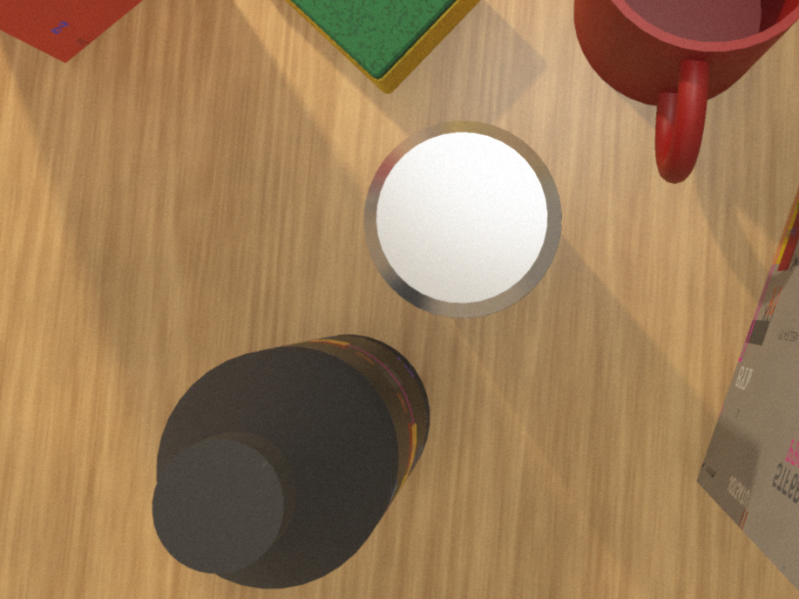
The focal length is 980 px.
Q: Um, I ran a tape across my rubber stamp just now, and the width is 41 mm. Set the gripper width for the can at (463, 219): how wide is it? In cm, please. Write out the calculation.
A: Distance from the camera ≈ 26.1 cm
Opposite edges: (374, 263), (550, 175)
Apparent span = √((550 - 374)² + (263 - 175)²) = 197 px
Physical span = distance from the camera · apparent span / focal length = 26.1 · 197 / 980 = 5.2 cm
